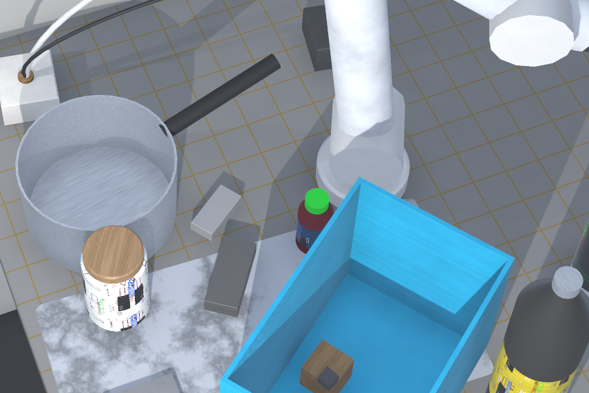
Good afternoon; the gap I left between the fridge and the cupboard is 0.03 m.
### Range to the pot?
2.05 m

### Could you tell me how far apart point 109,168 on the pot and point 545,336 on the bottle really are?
0.66 m

